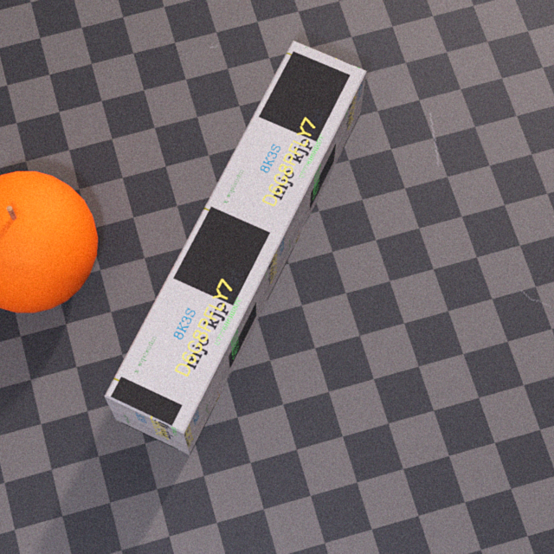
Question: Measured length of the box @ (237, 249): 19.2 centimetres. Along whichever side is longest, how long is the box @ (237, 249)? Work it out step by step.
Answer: Physical span = 19.2 cm (given)
No estimate is needed, so the answer is 19.2 cm.
